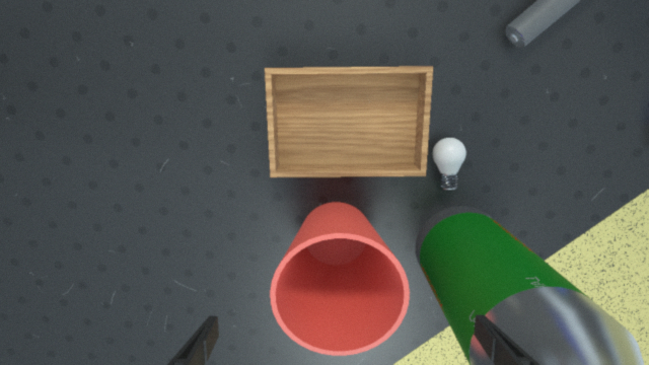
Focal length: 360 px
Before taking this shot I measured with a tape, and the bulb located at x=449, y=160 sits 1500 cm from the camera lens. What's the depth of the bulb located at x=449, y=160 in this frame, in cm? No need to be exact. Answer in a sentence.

About 25 cm, going by the photo. Is 1500 cm a typo?

